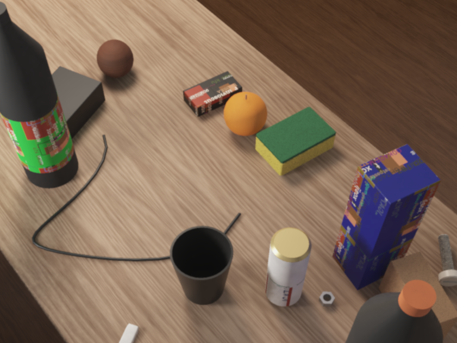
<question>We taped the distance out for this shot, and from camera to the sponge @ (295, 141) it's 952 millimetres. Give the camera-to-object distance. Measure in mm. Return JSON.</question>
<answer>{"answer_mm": 952}</answer>
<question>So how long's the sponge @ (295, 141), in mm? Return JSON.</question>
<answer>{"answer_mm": 112}</answer>
